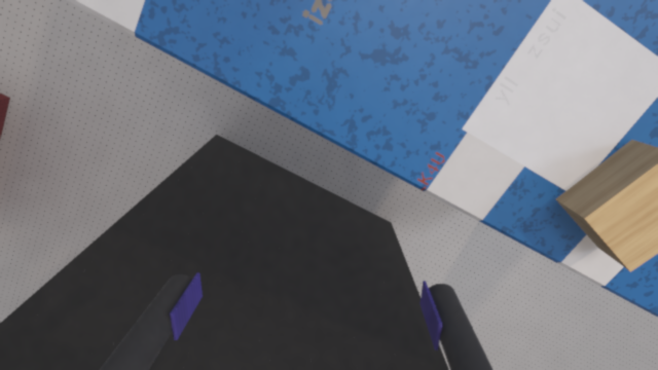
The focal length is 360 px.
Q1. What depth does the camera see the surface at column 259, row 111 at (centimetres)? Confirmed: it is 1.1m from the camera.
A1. 110 cm.

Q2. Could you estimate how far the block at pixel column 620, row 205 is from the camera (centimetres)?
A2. 15.1 cm.

